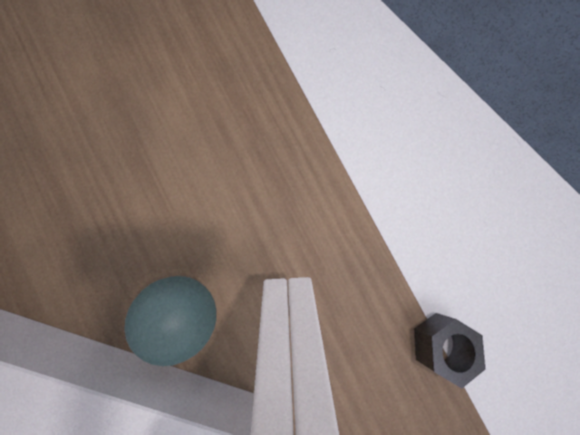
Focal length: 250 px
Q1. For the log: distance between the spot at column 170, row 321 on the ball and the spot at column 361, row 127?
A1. From the spot at column 170, row 321 on the ball to the spot at column 361, row 127 it is 0.161 metres.

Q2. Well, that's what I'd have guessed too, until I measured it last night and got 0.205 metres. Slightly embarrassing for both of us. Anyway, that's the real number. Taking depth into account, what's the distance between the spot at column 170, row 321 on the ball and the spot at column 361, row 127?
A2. The direct distance between the spot at column 170, row 321 on the ball and the spot at column 361, row 127 works out to 0.205 metres.

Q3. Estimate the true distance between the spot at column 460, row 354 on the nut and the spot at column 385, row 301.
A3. Measured point to point, the spot at column 460, row 354 on the nut and the spot at column 385, row 301 are 0.068 metres apart.

